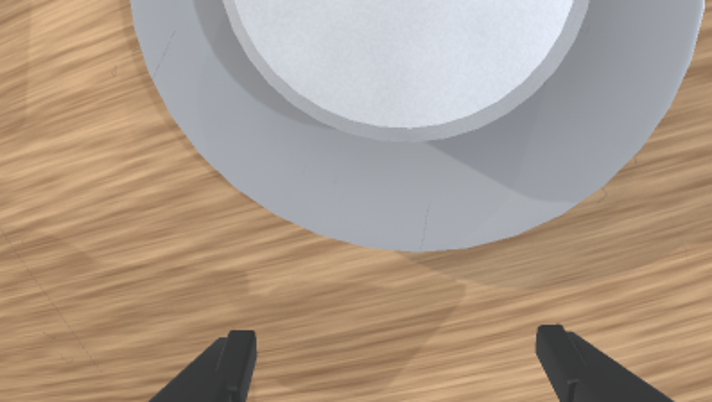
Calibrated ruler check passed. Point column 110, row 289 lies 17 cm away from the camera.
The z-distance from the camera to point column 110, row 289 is 17 cm.
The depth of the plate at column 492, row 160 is 14 cm.
